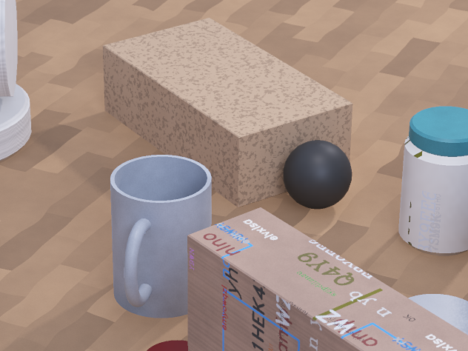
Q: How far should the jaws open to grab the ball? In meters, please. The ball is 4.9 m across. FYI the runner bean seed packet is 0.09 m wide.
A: Roughly 0.06 m. The 4.9 m figure must have the wrong number or unit.
